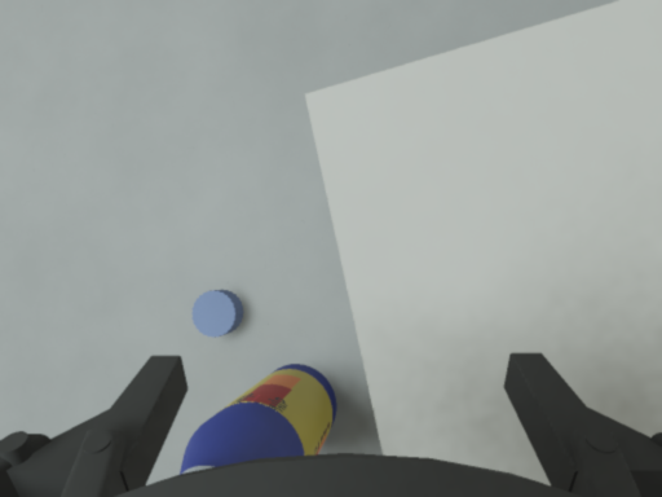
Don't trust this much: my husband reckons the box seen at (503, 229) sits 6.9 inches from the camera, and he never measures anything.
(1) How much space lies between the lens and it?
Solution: It's about 7.7 inches away.
